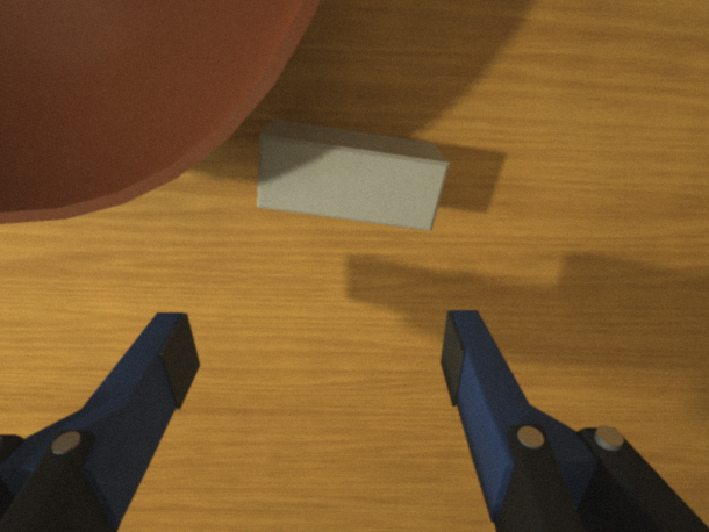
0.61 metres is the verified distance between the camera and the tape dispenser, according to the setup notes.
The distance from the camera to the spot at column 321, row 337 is 0.2 metres.
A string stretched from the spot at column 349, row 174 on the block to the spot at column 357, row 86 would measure 0.04 metres.
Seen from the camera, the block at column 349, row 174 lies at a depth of 0.13 metres.
